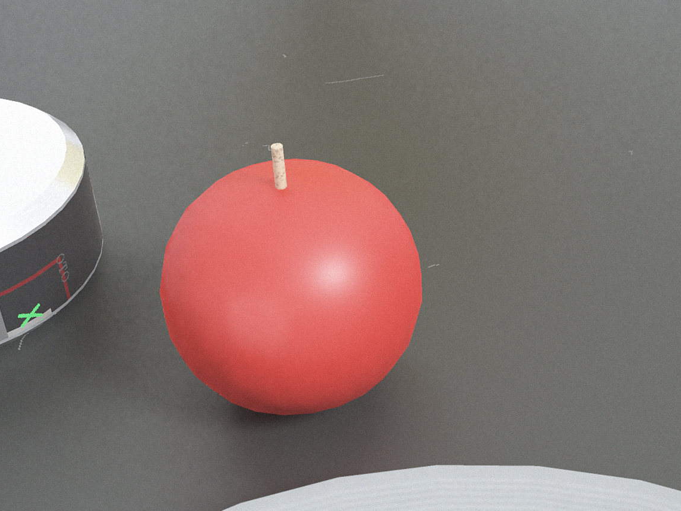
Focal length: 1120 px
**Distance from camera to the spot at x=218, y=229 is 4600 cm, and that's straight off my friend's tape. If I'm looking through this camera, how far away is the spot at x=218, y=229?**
It looks closer to 23.8 cm, so I'd double-check that 4600 cm.

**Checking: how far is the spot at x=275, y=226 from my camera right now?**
about 23.4 cm

